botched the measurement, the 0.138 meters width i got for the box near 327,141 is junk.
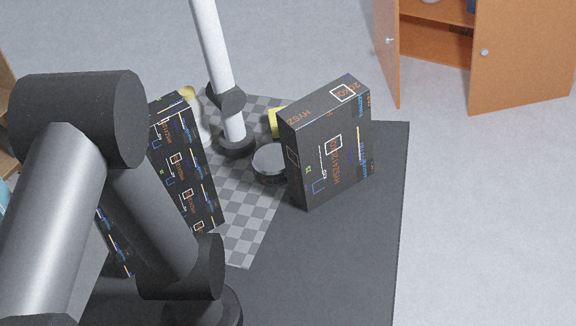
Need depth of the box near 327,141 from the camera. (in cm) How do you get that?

Physical span ≈ 17.3 cm
Endpoints: (285, 166), (371, 119)
Apparent span = √((371 - 285)² + (166 - 119)²) = 98 px
Focal length ≈ 700 px
Distance from the camera = focal length × physical span / apparent span = 700 × 17.3 / 98 = 123.6 cm
